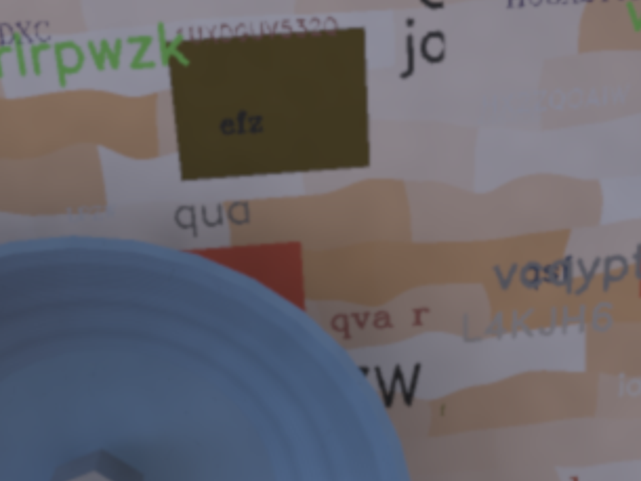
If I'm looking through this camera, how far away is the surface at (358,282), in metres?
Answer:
0.251 m
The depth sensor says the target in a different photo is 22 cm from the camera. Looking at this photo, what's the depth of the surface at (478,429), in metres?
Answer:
0.265 m
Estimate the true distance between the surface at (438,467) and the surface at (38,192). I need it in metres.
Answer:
0.141 m
